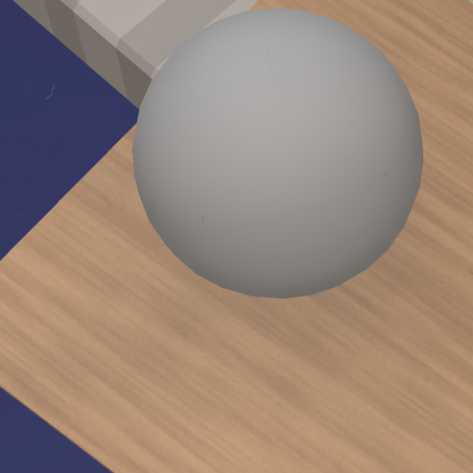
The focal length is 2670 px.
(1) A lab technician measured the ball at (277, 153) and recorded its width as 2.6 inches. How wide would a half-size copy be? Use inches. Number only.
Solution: 1.3
